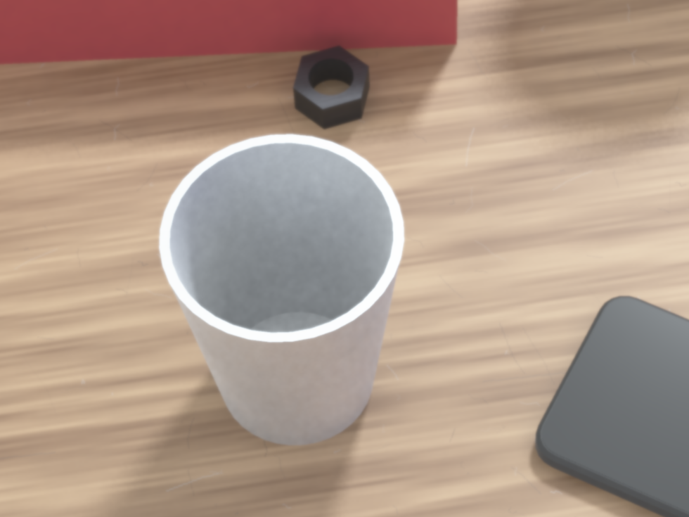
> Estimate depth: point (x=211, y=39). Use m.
0.824
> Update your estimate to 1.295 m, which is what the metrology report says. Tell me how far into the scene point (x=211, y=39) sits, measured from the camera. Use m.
1.295
